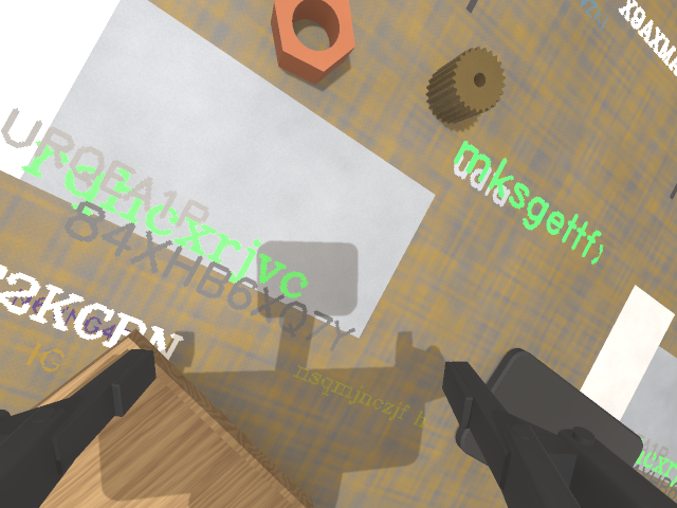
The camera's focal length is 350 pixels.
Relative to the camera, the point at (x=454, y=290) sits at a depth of 202mm.
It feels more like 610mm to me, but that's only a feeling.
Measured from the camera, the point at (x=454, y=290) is 202mm away.
